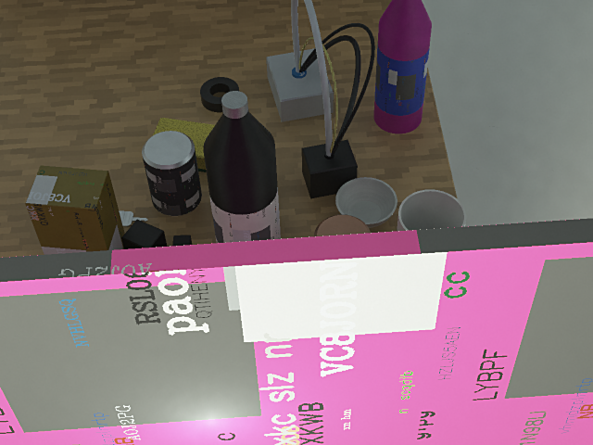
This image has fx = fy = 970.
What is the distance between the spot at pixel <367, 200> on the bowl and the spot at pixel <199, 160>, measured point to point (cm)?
25.8 centimetres
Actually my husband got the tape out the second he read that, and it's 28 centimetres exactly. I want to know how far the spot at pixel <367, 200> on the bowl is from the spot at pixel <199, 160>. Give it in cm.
28 centimetres
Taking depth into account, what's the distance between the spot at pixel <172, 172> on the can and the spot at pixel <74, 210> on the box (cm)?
18 centimetres
